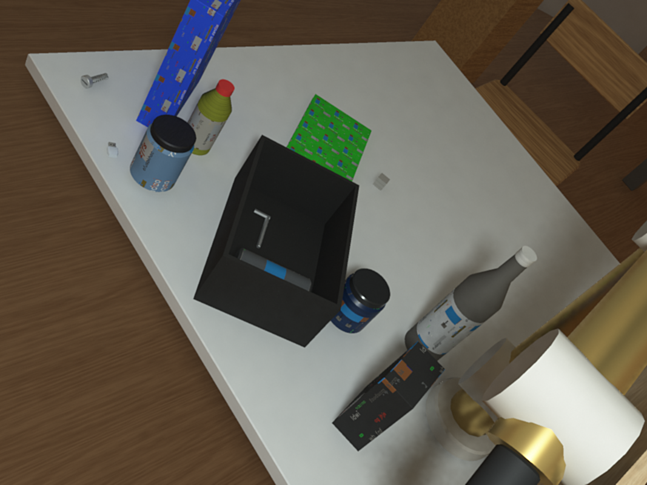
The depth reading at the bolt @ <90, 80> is 51 inches.
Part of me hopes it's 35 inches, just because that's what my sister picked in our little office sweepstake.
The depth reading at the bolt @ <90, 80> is 51 inches.
